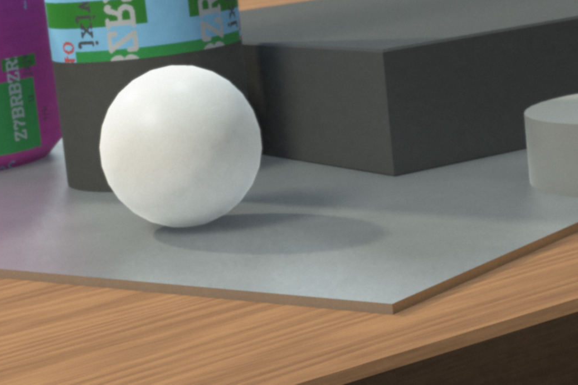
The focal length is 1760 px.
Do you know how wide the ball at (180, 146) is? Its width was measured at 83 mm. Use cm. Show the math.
Real size ≈ 8.3 cm (your figure)
Answer: 8.3 cm
